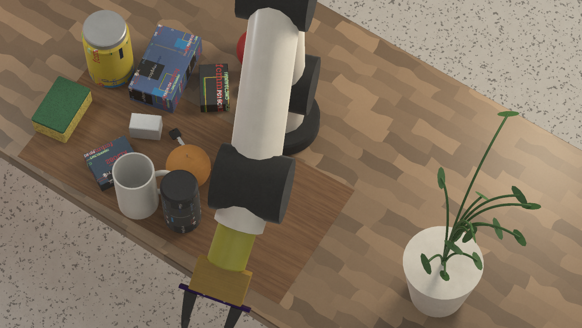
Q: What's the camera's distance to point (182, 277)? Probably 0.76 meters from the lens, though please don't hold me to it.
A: 3.49 meters
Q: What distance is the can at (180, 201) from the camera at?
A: 2.68 meters
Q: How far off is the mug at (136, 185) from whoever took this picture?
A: 2.83 meters
